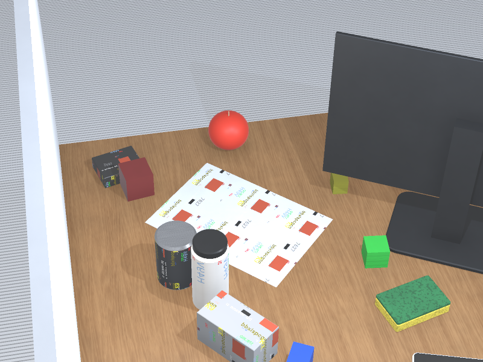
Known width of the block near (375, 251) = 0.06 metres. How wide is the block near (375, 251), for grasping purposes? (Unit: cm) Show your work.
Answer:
Real size ≈ 6.0 cm, as given
So the width is 6.0 cm.
